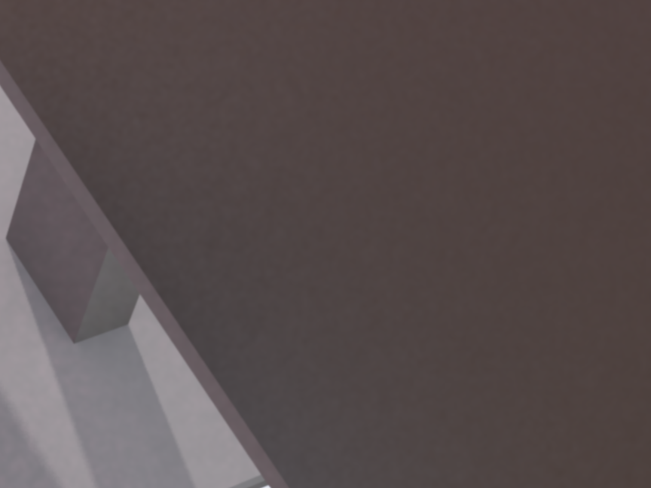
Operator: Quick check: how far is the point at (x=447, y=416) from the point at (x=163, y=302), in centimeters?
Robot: 15.4 cm.
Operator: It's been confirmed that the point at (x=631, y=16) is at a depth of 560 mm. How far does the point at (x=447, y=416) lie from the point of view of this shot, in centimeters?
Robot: 67.4 cm.
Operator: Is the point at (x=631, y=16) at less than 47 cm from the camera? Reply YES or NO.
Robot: NO.
